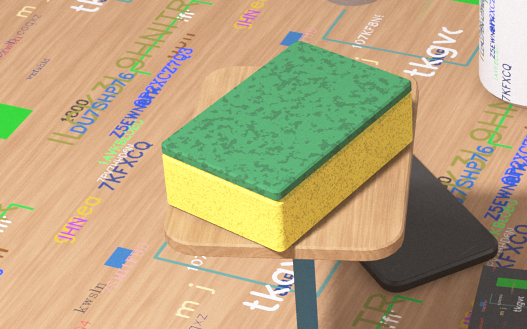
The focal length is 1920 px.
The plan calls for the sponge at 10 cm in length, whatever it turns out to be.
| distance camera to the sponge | 88 cm. |
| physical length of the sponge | 12 cm. |
